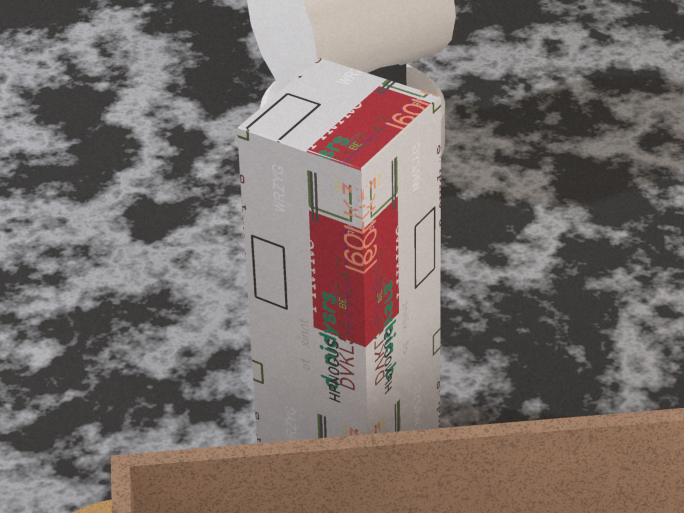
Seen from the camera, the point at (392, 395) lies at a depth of 108 cm.
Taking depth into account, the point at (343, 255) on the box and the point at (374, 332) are 4.9 cm apart.
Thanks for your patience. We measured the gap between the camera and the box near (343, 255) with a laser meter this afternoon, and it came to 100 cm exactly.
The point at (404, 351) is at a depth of 106.5 cm.
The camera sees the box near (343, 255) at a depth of 100 cm.
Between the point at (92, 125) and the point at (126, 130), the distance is 2.3 cm.
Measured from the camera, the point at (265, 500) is 96.1 cm away.
